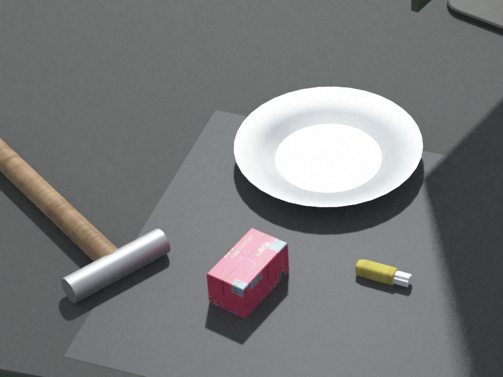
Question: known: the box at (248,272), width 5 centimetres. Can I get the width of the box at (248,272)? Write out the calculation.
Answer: Real size ≈ 5.0 cm (given)
There's nothing to calculate: the width is 5.0 cm.
